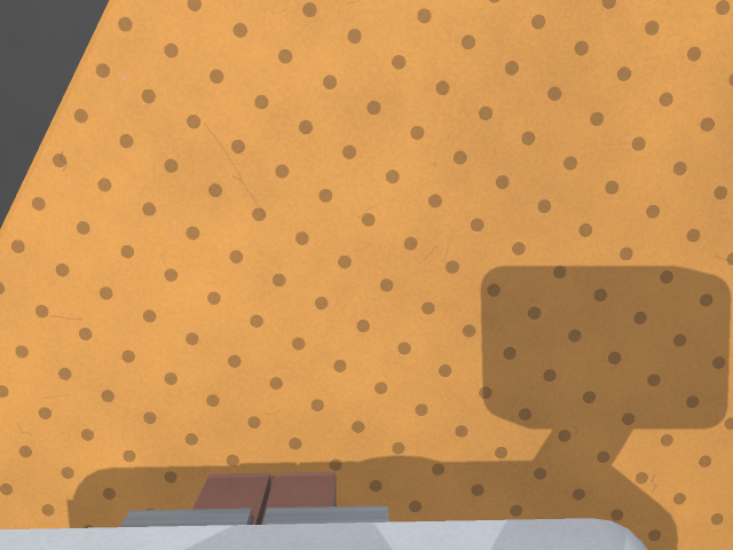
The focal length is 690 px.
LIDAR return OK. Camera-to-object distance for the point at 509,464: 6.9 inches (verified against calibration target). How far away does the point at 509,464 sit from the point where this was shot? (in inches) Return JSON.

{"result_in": 6.9}

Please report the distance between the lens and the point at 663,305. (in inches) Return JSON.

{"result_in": 6.6}

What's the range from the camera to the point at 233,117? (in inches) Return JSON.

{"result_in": 6.3}

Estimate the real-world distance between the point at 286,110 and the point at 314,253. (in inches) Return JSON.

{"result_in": 1.3}

